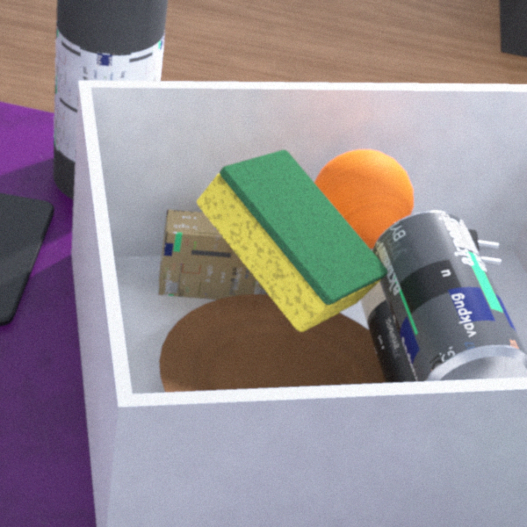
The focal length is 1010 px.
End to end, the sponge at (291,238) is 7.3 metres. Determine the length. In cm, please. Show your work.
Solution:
7.3 metres can't be right, so I'll go by the picture.
Distance ≈ 64.0 cm
Edge pixels: (233, 163), (348, 307)
Size in the image = √((348 − 233)² + (307 − 163)²) = 184 px
Actual size = distance × size in the image / focal length = 64.0 × 184 / 1010 = 11.7 cm
